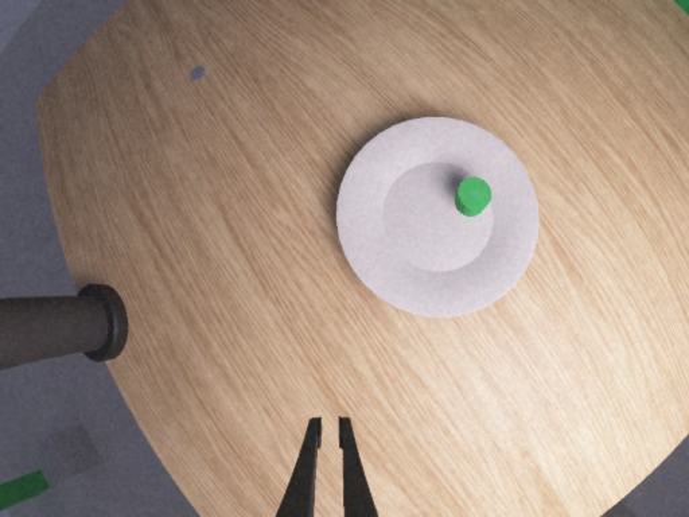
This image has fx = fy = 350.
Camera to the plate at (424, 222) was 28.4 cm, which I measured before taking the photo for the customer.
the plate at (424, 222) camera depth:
28.4 cm
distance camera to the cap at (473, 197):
25.4 cm
